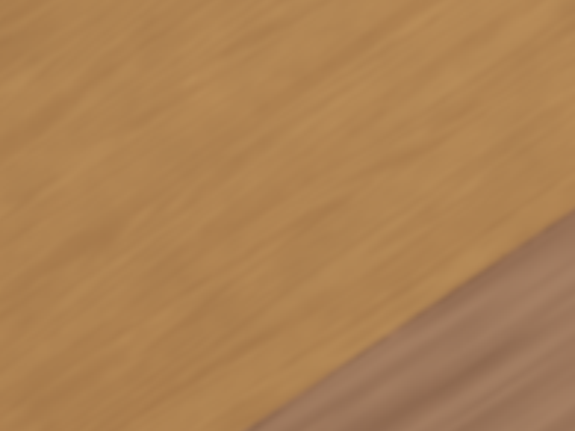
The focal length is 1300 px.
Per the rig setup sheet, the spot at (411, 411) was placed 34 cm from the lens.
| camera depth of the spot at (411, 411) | 34 cm |
